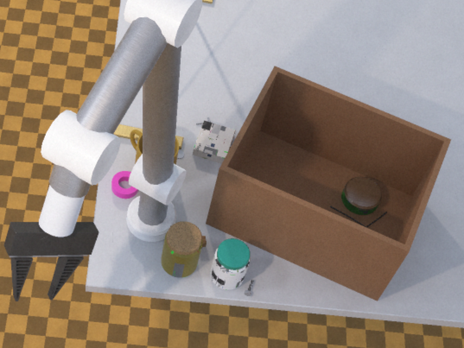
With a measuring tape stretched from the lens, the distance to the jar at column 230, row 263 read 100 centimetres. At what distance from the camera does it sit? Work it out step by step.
Distance from the camera ~ 100.0 cm (your figure)
So the depth is 100.0 cm.
